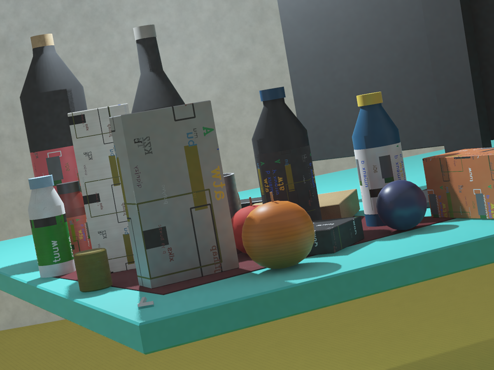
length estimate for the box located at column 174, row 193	18 cm
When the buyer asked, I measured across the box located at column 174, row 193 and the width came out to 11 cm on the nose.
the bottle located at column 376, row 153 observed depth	132 cm
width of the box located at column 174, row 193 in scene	11 cm
